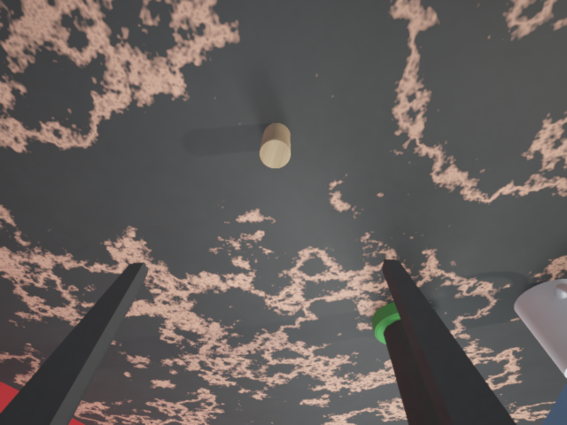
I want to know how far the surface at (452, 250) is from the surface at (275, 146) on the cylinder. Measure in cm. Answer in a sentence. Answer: As the crow flies, the surface at (275, 146) on the cylinder to the surface at (452, 250) is 25.1cm.
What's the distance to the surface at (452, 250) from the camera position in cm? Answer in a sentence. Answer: Relative to the camera, the surface at (452, 250) sits at a depth of 32.2cm.
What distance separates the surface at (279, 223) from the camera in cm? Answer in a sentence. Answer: The camera sees the surface at (279, 223) at a depth of 30.4cm.
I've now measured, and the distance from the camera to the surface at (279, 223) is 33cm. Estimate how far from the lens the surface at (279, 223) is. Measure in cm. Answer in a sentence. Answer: Seen from the camera, the surface at (279, 223) lies at a depth of 33cm.
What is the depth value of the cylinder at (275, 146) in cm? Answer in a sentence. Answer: The cylinder at (275, 146) is at a depth of 22.8cm.
